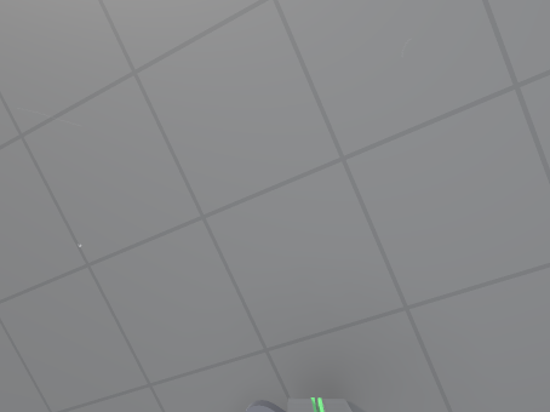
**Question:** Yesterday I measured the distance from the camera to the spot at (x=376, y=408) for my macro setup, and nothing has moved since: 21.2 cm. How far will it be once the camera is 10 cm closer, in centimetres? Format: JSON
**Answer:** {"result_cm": 11.2}

